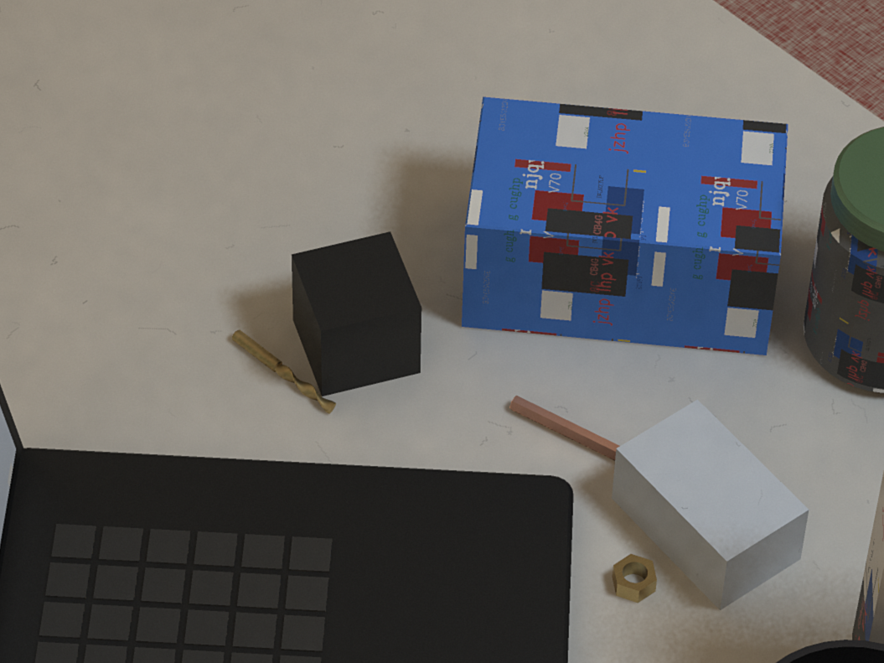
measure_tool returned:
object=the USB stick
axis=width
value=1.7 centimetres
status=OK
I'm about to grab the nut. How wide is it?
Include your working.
Depth ≈ 135.3 cm
Edges: (612, 578), (656, 578)
Apparent size = 656 − 612 = 44 px
Focal length ≈ 3400 px
Physical size = depth × apparent size / focal length = 135.3 × 44 / 3400 = 1.8 cm
